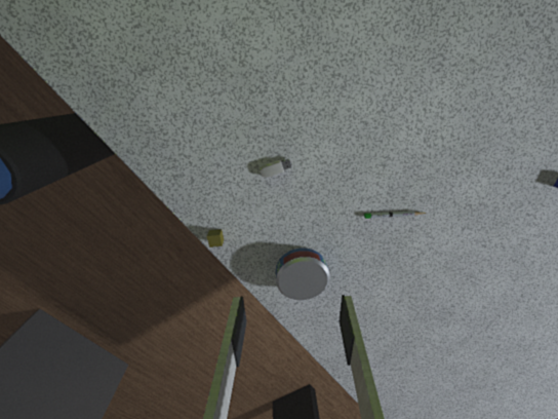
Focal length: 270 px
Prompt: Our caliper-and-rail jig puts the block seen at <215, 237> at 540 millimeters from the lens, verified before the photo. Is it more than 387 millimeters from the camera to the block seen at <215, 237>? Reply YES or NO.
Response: YES

